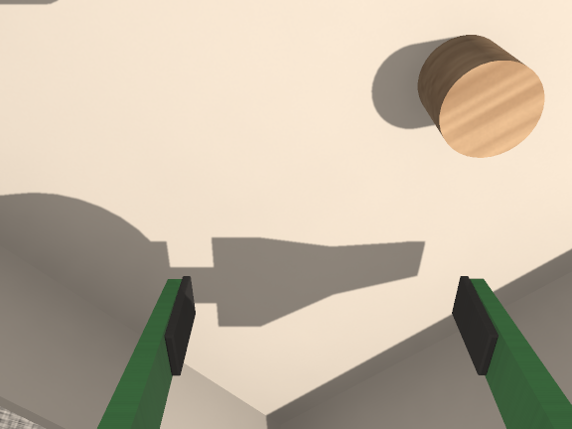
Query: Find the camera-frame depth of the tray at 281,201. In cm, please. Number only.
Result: 14.3
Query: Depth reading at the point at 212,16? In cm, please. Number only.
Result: 11.4
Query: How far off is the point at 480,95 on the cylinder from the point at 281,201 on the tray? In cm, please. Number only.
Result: 6.4
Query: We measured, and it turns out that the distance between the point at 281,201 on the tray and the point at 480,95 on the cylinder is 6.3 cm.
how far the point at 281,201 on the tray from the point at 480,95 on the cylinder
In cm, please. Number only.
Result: 6.3
